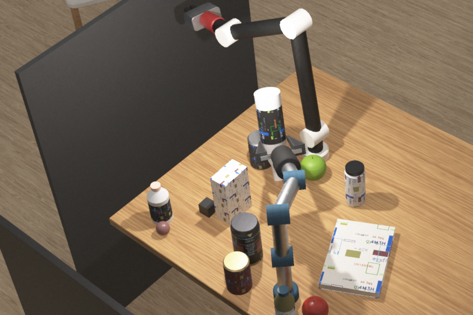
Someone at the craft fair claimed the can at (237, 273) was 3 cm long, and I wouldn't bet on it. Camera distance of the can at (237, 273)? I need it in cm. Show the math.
Physical size ≈ 12.6 cm
Opposite edges: (234, 251), (241, 294)
Apparent size = √((241 − 234)² + (294 − 251)²) = 44 px
Focal length ≈ 1070 px
Depth = focal length × physical size / apparent size = 1070 × 12.6 / 44 = 306.4 cm
